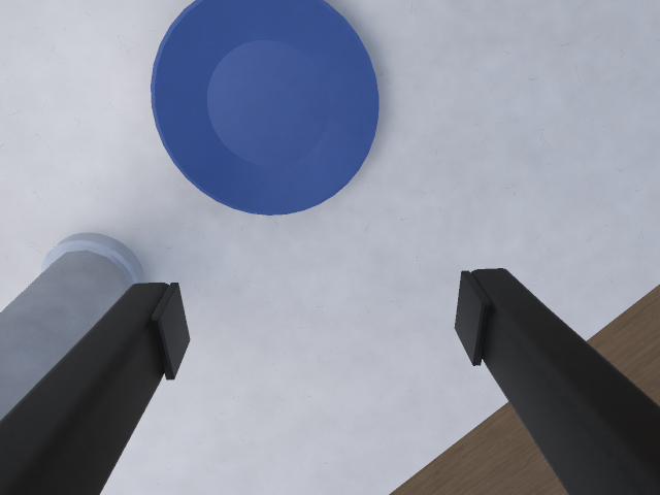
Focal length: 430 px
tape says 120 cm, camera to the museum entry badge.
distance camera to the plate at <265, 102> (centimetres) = 37
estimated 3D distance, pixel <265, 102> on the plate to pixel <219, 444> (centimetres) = 43
